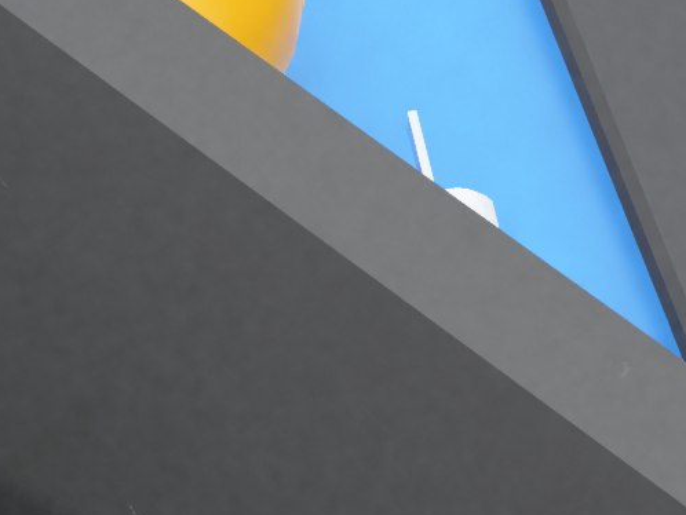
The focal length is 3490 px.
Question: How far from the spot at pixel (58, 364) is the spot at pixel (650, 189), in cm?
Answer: 17.9 cm.

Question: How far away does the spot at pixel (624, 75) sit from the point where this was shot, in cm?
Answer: 59.9 cm.

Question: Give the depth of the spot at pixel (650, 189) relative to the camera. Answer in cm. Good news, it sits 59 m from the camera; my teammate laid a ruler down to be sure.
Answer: It looks closer to 58.8 cm, so I'd double-check that 59 m.

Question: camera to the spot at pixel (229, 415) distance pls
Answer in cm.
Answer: 40.4 cm.

